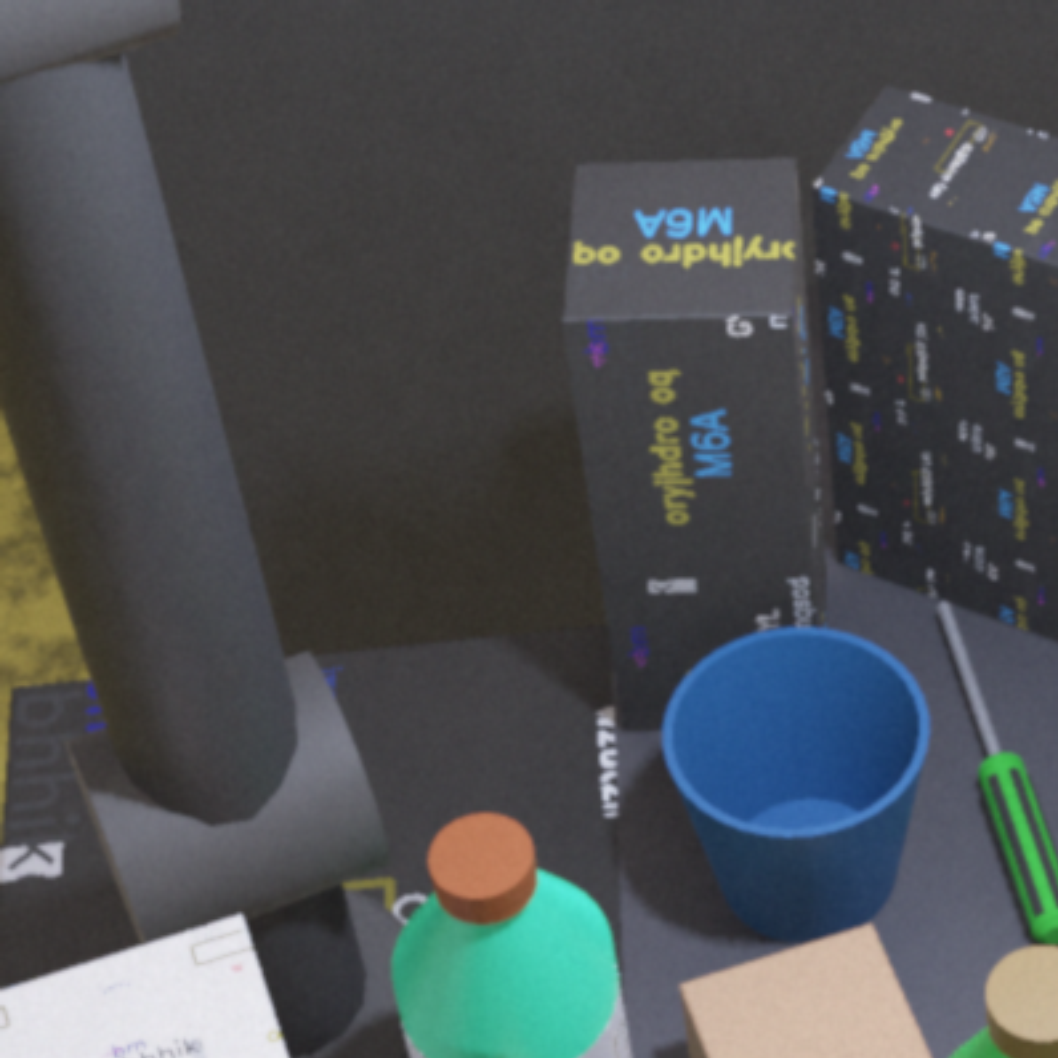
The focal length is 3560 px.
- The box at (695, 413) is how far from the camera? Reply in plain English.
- The box at (695, 413) sits about 44.8 in away.
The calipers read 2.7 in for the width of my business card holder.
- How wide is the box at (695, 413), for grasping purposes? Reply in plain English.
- About 3 in.
